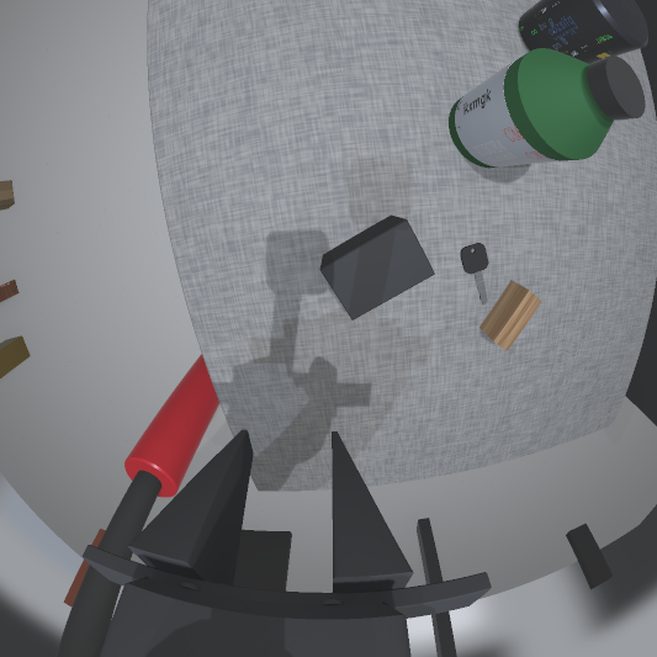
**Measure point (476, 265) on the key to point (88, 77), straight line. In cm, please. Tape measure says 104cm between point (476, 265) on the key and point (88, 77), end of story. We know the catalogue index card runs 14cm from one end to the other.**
104

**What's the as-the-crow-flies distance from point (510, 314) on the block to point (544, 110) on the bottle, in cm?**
12

